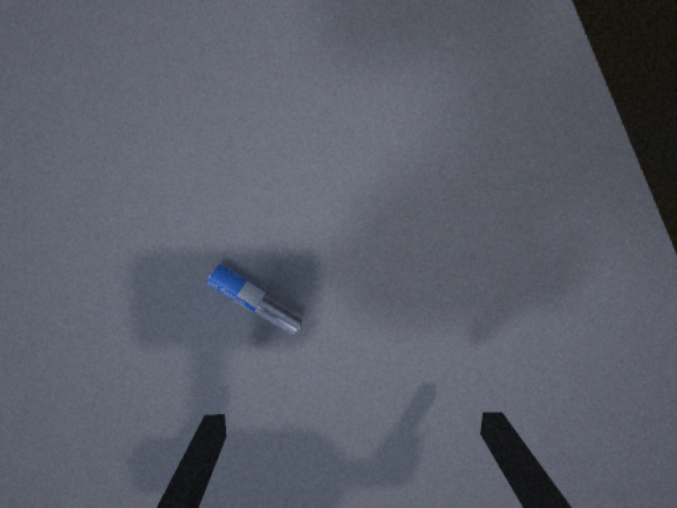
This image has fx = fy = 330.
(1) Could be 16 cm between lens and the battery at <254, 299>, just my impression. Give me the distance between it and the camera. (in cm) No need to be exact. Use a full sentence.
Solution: The battery at <254, 299> has a depth from the camera of 14 cm.
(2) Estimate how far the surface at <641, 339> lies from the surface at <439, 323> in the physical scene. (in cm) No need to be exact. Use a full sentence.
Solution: The surface at <439, 323> and the surface at <641, 339> are 10 cm apart.
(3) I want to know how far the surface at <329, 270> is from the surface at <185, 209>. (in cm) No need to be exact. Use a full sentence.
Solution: A straight line from the surface at <329, 270> to the surface at <185, 209> would be 7 cm long.
